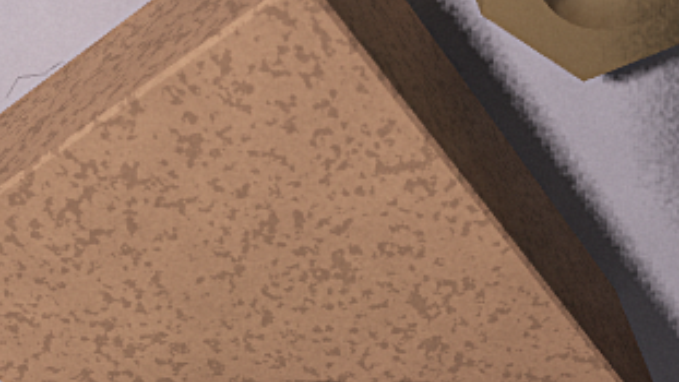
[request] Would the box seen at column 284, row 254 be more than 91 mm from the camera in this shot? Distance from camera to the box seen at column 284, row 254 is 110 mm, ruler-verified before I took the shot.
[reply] yes
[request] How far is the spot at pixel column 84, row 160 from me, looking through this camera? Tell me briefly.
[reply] 101 mm.
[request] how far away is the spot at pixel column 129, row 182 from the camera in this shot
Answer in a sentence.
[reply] It's 103 mm away.
